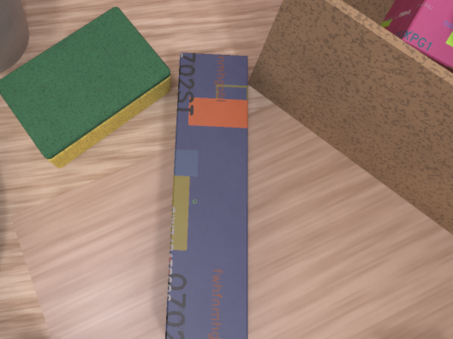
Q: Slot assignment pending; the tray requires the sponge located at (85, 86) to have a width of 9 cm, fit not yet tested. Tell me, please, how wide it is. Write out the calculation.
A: Depth ≈ 27.0 cm
Edges: (24, 127), (146, 42)
Apparent size = √((146 - 24)² + (127 - 42)²) = 149 px
Focal length ≈ 420 px
True size = depth · apparent size / focal length = 27.0 · 149 / 420 = 9.6 cm
